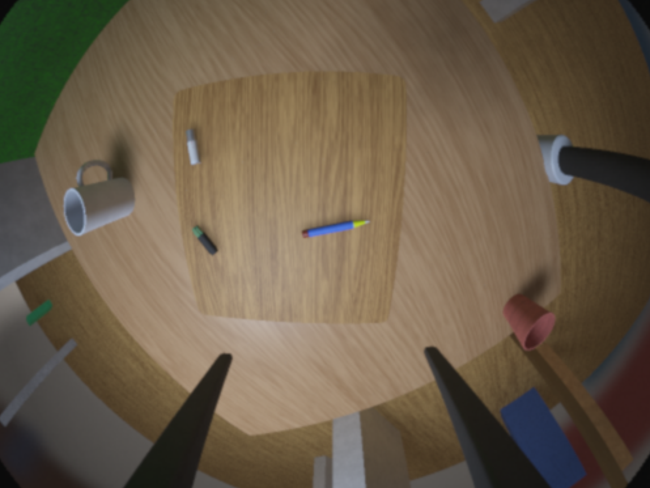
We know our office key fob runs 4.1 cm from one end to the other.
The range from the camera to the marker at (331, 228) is 31.8 cm.
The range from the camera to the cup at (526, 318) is 30.5 cm.
